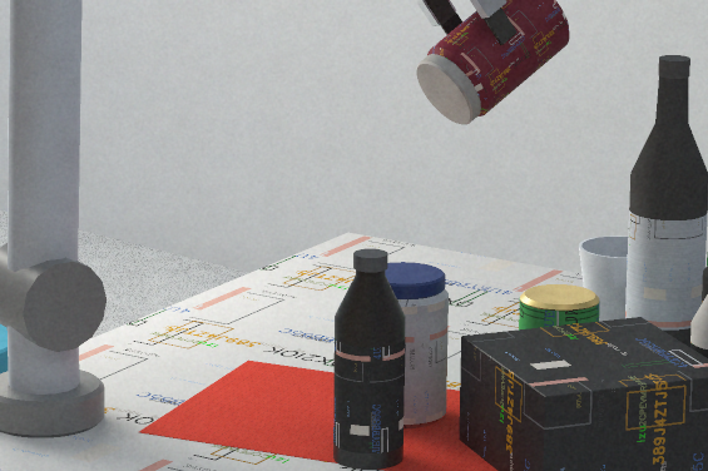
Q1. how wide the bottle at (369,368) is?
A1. approx. 0.06 m

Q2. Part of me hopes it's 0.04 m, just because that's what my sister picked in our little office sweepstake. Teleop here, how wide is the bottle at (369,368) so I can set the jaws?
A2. approx. 0.06 m

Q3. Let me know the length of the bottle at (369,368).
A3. approx. 0.19 m

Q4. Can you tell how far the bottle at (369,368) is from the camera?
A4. approx. 2.6 m

